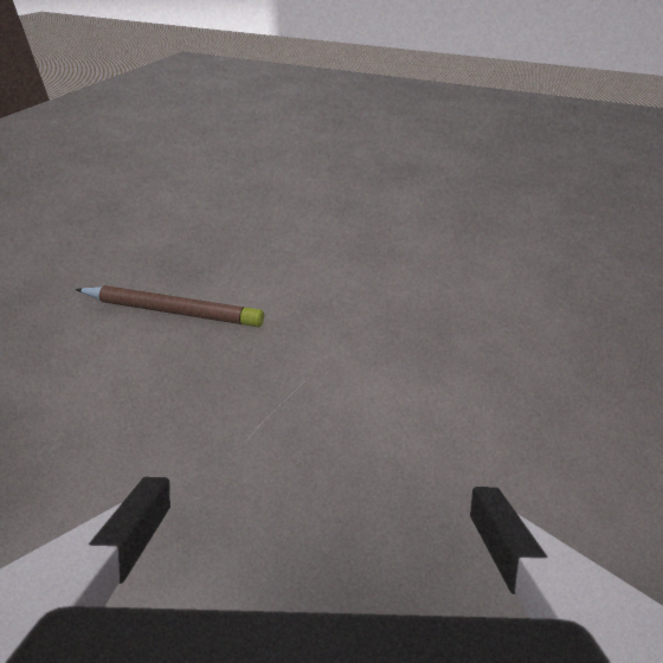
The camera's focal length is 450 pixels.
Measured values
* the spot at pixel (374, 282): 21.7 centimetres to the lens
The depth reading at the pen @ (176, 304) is 19 centimetres.
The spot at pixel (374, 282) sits 21.7 centimetres from the camera.
